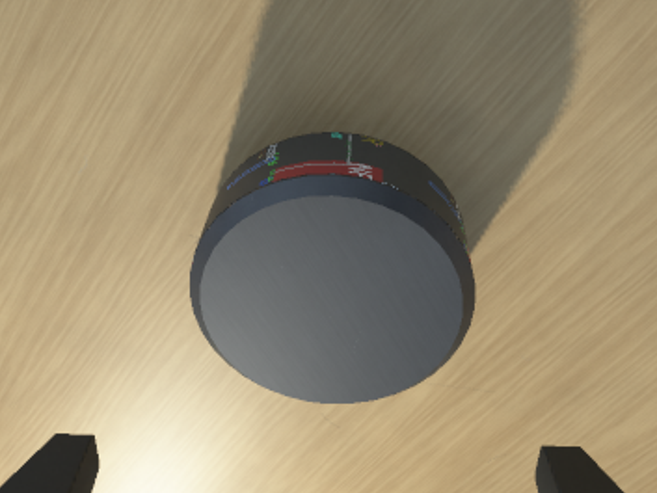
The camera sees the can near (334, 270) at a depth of 214 mm.
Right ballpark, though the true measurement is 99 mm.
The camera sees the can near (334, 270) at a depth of 99 mm.
